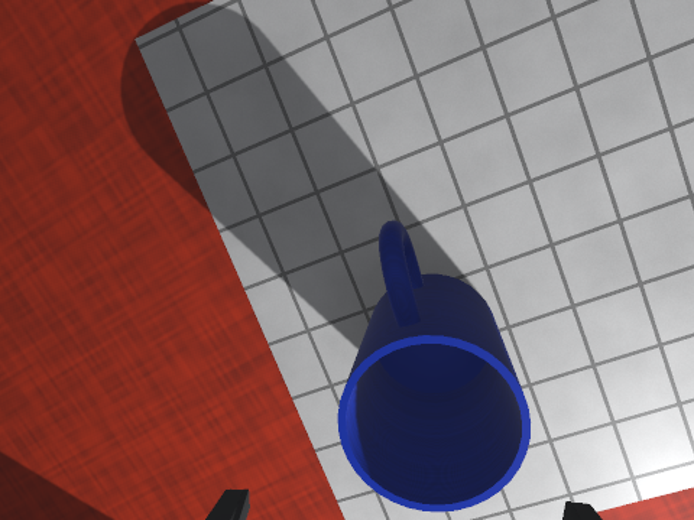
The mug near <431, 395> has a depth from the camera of 0.284 metres.
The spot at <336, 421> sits 0.302 metres from the camera.
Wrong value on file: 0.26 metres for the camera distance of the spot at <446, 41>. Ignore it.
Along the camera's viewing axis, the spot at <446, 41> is 0.255 metres out.
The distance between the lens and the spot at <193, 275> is 0.3 metres.
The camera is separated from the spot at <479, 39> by 0.252 metres.
